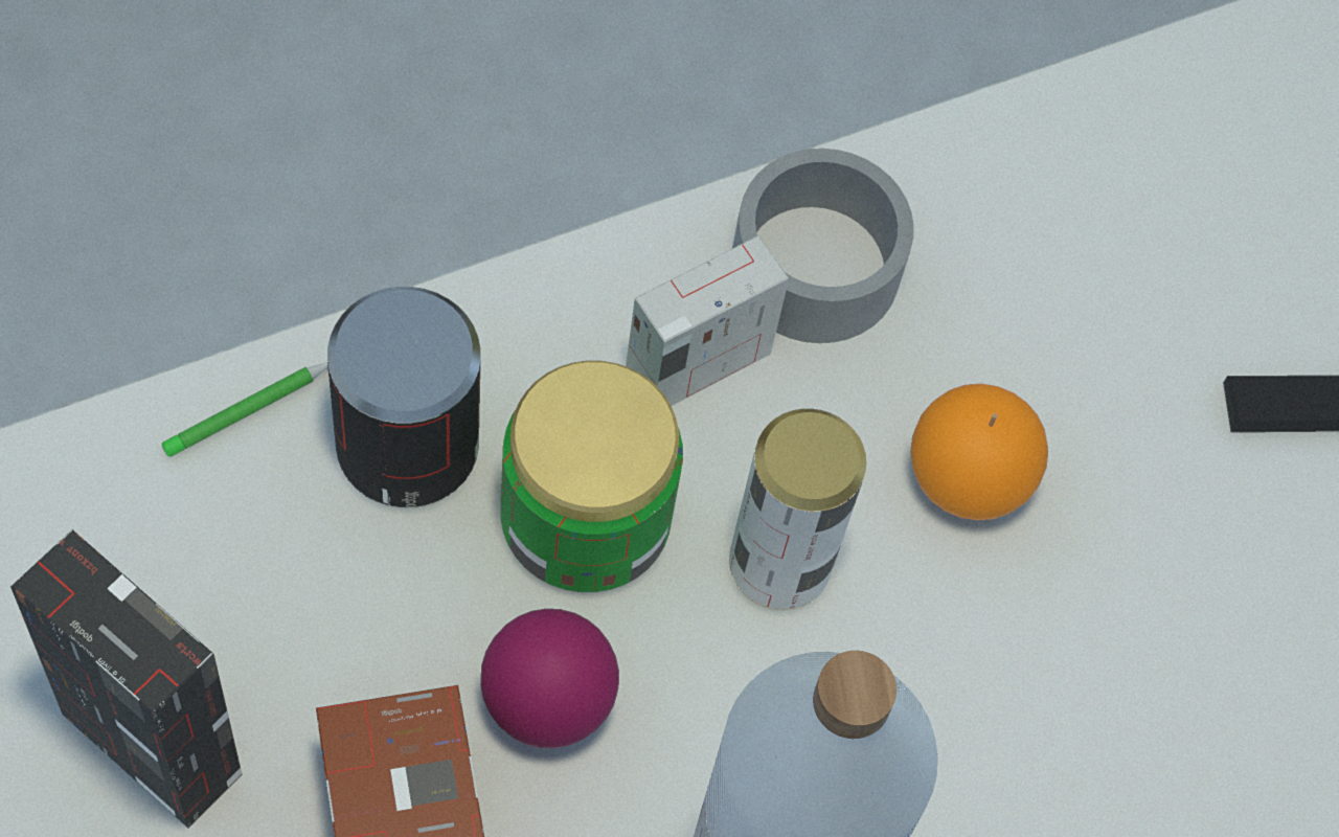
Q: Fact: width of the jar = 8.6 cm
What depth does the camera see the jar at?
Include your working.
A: Actual span ≈ 8.6 cm, as given
Opposite edges: (502, 472), (679, 480)
Apparent span = sqrt((679 - 502)^2 + (480 - 472)^2) = 177 px
Focal length ≈ 2600 px
Depth = focal length * actual span / apparent span = 2600 * 8.6 / 177 = 126.3 cm
